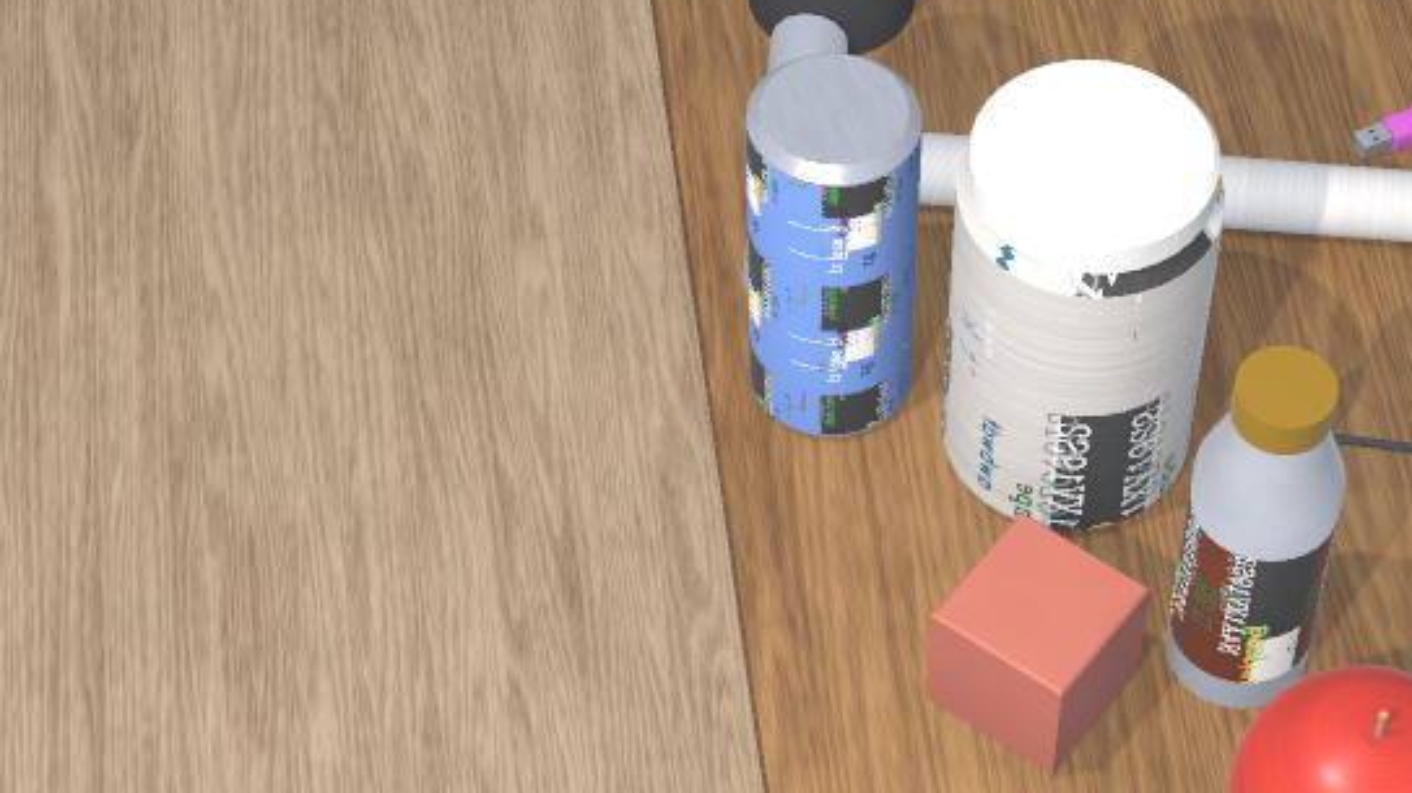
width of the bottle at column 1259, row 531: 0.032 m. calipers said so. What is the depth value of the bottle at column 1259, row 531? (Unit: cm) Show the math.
Actual size ≈ 3.2 cm (from the question)
Edges: (1187, 511), (1332, 542)
Apparent size = √((1332 - 1187)² + (542 - 511)²) = 148 px
Focal length ≈ 3470 px
Distance from the camera = focal length · actual size / apparent size = 3470 · 3.2 / 148 = 75.0 cm
